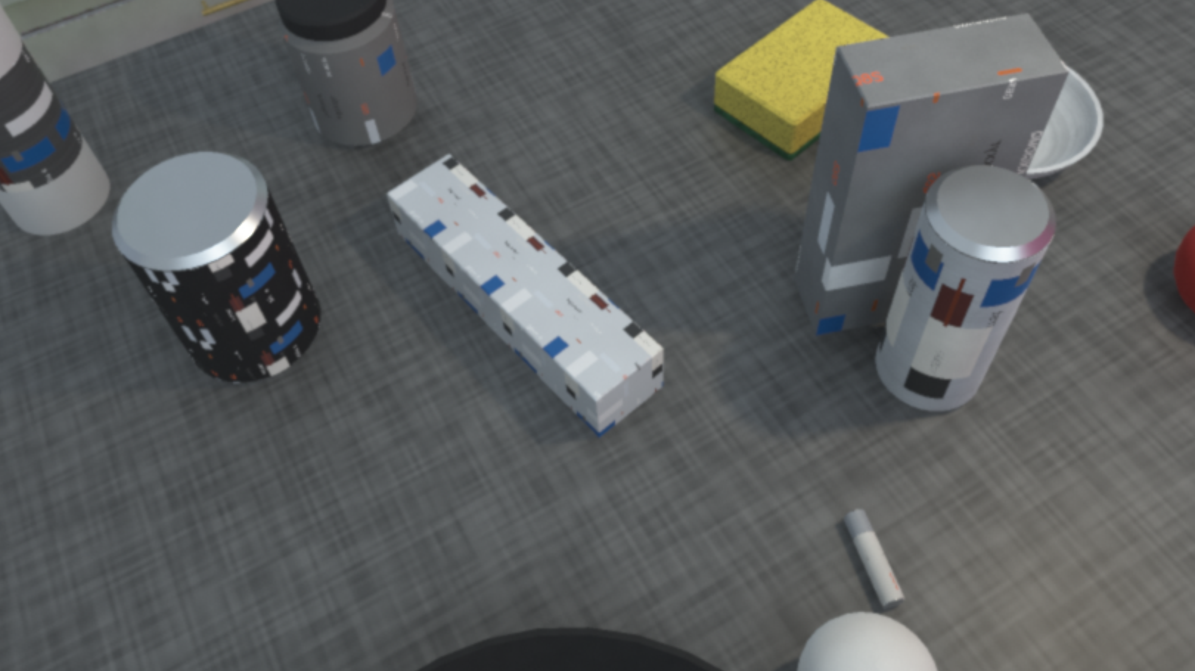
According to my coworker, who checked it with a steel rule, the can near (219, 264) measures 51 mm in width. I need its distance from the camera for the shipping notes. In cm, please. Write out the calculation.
Physical size = 5.1 cm (as stated)
Endpoints: (159, 308), (283, 225)
Size in the image = √((283 - 159)² + (308 - 225)²) = 149 px
Focal length ≈ 1040 px
Depth = focal length × physical size / size in the image = 1040 × 5.1 / 149 = 35.6 cm
